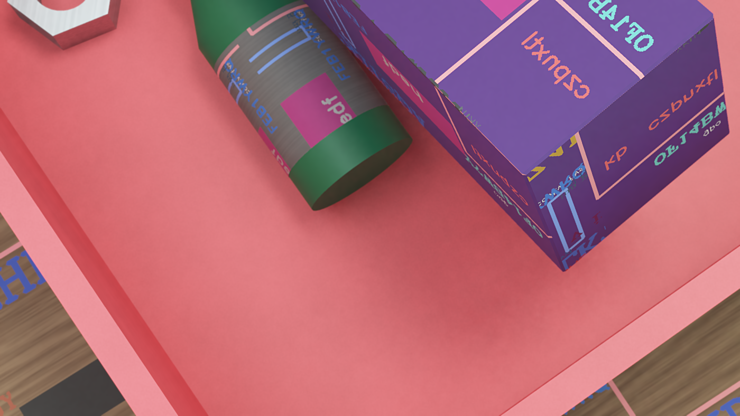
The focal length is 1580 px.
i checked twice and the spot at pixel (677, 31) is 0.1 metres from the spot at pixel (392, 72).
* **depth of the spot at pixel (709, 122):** 0.475 metres
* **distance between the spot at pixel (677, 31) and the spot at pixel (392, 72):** 0.1 metres
